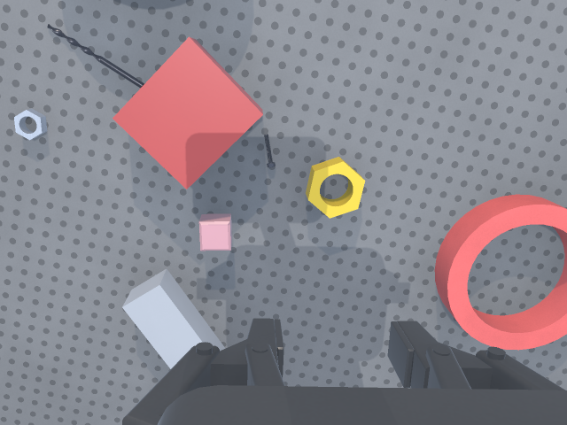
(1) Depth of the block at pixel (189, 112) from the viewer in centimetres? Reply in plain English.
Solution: Depth: 28.1 cm.
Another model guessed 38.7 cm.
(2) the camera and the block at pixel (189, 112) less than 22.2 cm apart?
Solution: No.
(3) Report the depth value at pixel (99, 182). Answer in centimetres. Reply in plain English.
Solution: I'd say 32.2 cm.
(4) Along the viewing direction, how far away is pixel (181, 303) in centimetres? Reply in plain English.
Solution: Estimated at 33.2 cm.
